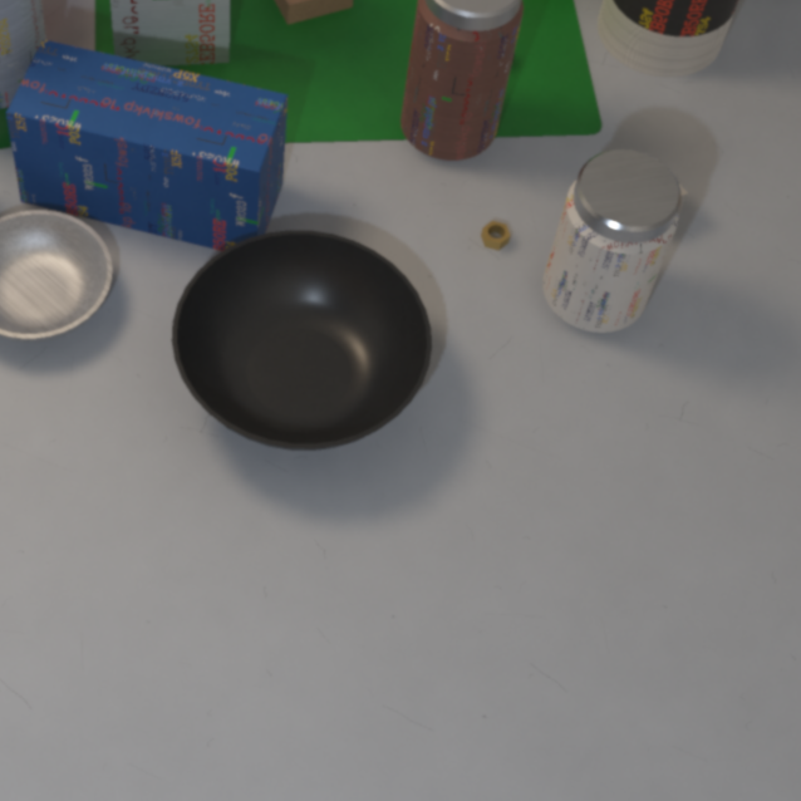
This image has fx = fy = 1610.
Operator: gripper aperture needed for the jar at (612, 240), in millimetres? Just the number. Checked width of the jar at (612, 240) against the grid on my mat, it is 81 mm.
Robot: 81
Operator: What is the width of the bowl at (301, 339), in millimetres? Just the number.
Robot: 198
